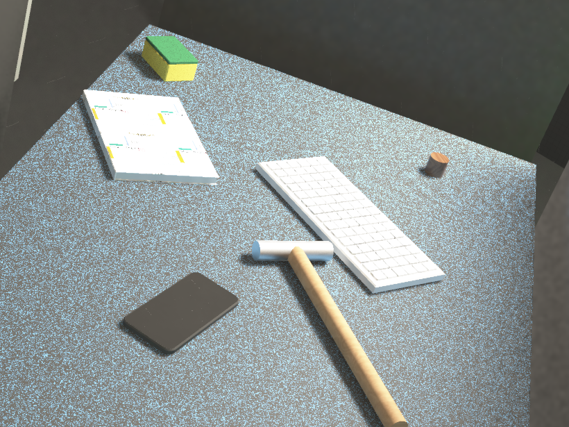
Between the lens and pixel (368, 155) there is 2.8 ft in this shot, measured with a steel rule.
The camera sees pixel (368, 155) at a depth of 2.8 ft.
